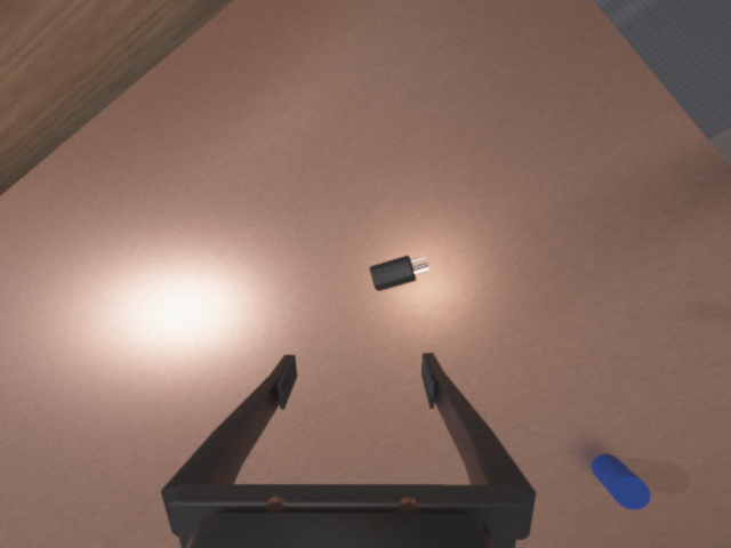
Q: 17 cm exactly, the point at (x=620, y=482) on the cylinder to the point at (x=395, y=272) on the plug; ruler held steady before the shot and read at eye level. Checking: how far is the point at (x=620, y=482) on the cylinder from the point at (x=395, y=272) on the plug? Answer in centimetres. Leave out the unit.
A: 17
